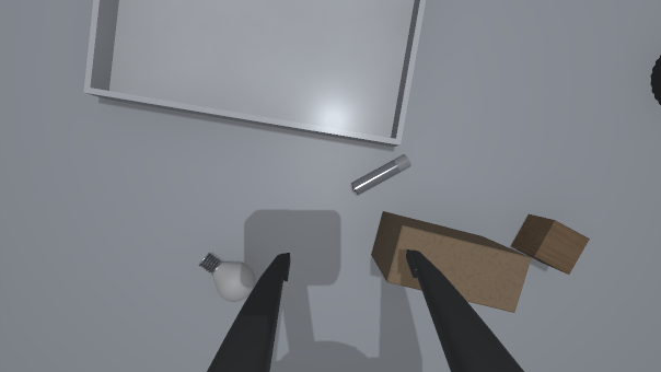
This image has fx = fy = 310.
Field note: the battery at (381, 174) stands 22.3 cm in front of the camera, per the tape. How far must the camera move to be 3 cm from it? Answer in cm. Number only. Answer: 19.3
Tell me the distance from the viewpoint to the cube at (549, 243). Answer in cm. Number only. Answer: 21.2
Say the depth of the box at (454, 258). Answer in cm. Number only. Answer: 18
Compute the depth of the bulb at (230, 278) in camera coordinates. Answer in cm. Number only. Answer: 21
